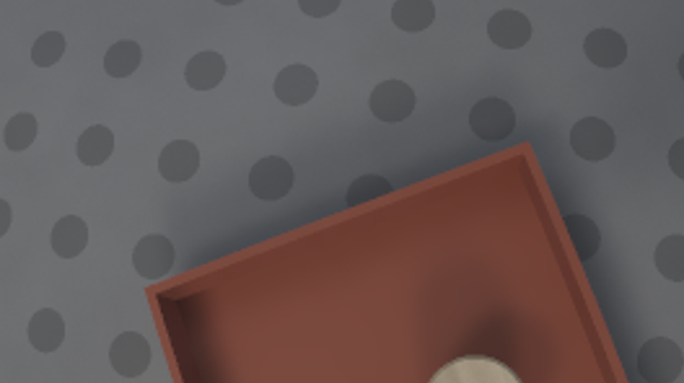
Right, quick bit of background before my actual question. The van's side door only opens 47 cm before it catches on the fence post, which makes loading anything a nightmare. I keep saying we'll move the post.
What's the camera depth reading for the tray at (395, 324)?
Seen from the camera, the tray at (395, 324) lies at a depth of 20.9 cm.
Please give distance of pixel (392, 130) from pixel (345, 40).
The segment joining pixel (392, 130) and pixel (345, 40) has a length of 3.3 cm.
